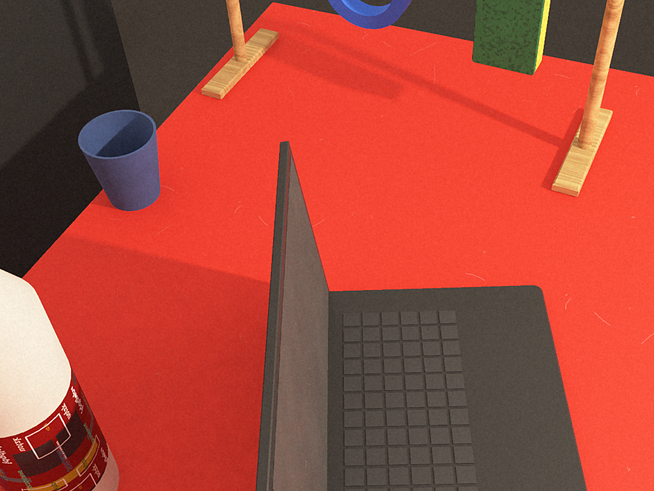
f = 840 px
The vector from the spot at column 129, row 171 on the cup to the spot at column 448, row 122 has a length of 40.2cm.
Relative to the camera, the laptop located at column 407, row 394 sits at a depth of 77cm.
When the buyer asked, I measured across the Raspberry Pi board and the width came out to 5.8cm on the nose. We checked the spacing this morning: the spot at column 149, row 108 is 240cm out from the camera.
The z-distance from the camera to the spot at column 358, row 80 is 118.5cm.
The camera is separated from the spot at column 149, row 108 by 240cm.
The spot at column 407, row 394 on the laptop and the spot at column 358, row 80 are 53.4cm apart.
